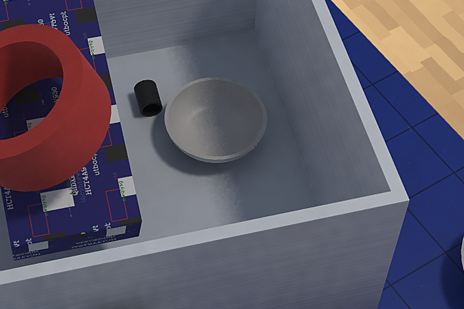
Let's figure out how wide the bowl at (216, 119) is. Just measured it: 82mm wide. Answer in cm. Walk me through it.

True size = 8.2 cm, as given
Answer: 8.2 cm
